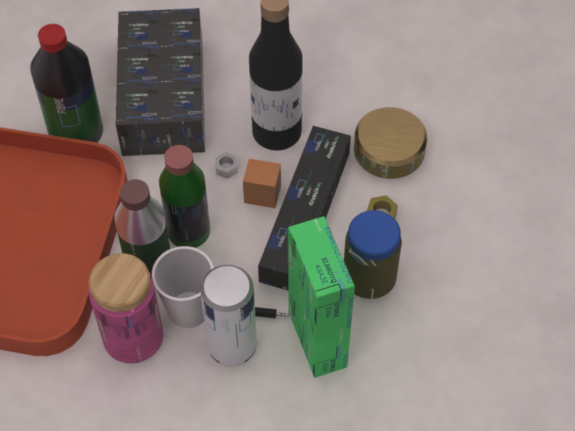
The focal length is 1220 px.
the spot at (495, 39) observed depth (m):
1.55
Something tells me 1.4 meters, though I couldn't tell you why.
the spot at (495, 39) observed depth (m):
1.55
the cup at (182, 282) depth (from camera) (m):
1.34
